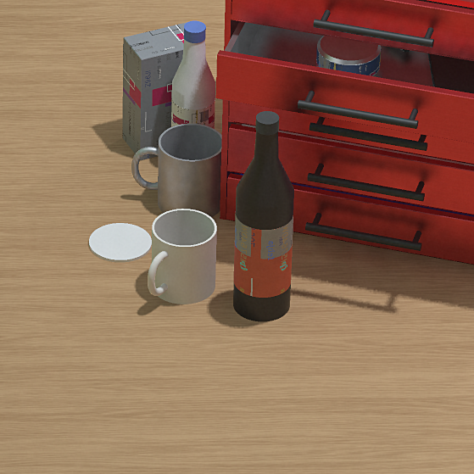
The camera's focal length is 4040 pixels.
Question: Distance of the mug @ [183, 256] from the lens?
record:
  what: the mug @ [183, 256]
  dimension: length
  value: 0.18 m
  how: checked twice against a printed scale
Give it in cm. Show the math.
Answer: Real span = 18.0 cm (your figure)
Endpoints: (180, 304), (184, 209)
Span in the image = sqrt((184 - 180)**2 + (304 - 209)**2) = 95 px
Depth = focal length * real span / span in the image = 4040 * 18.0 / 95 = 765.5 cm
